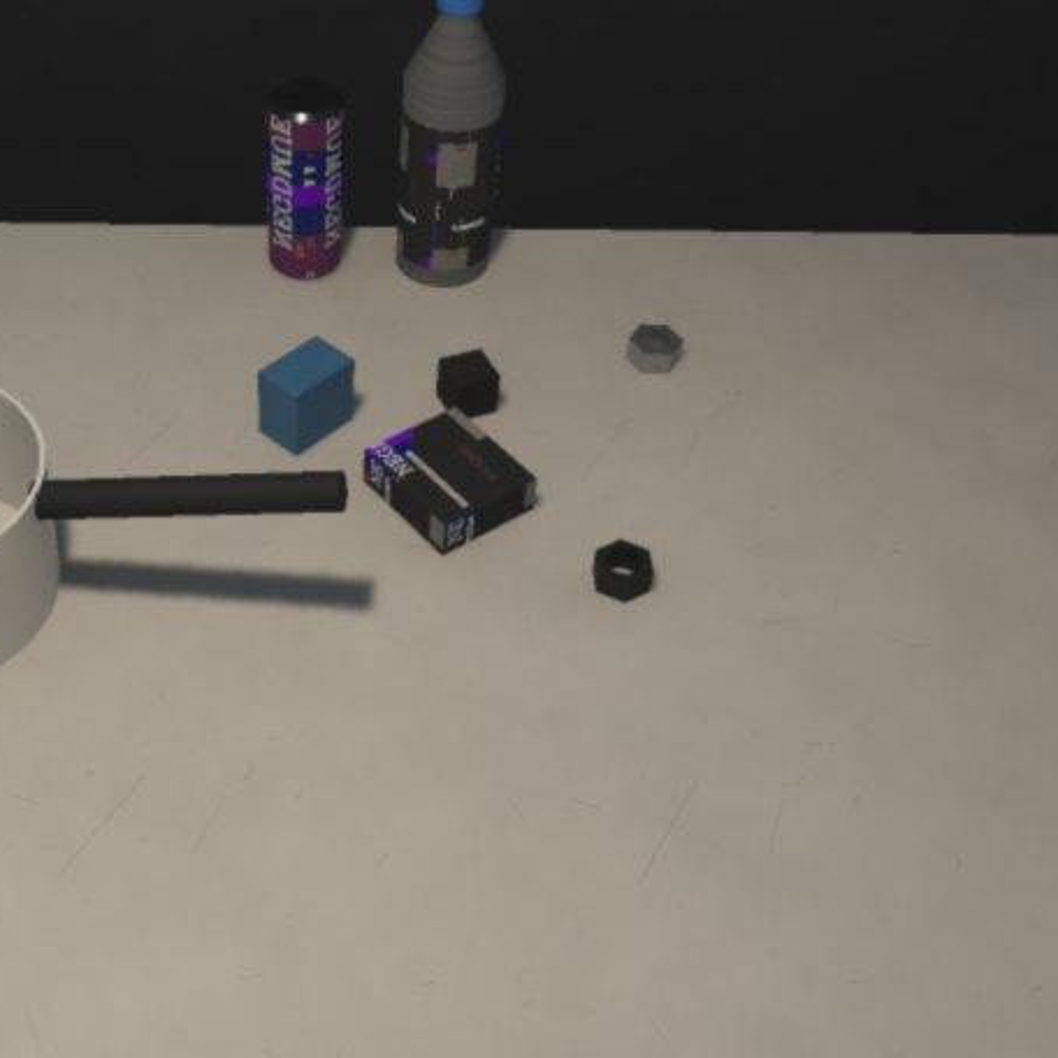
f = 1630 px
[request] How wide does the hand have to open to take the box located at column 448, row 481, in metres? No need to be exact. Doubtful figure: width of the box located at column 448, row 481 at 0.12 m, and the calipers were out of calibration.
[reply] 0.09 m
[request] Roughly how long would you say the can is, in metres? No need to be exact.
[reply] 0.14 m
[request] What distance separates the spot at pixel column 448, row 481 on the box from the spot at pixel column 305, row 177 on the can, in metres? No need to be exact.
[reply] 0.26 m
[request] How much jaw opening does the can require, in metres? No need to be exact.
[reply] 0.05 m
